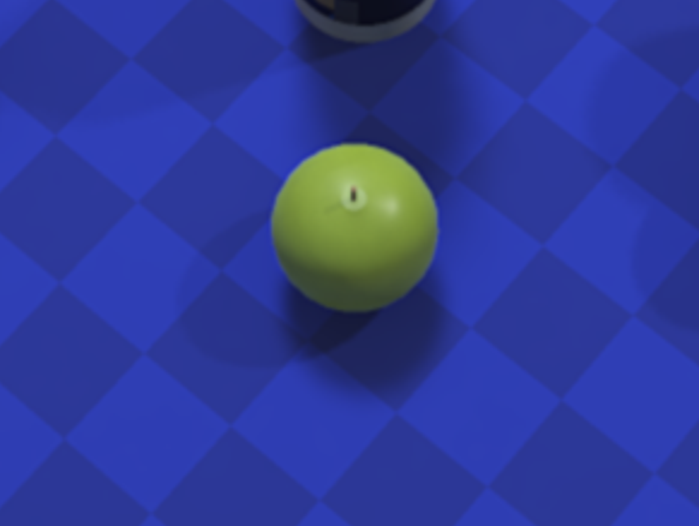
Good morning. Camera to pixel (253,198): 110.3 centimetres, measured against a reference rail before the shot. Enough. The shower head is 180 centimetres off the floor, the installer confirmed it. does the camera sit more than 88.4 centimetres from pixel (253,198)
Yes
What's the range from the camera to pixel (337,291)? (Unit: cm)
Along the camera's viewing axis, pixel (337,291) is 102.2 centimetres out.
